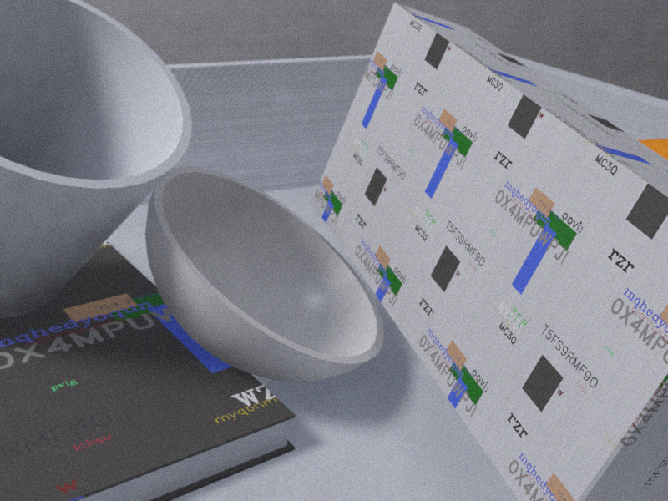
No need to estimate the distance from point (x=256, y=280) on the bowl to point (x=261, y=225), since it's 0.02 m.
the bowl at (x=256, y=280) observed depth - 0.28 m.
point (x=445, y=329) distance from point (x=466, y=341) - 0.01 m.
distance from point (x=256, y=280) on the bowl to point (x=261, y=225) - 0.02 m.
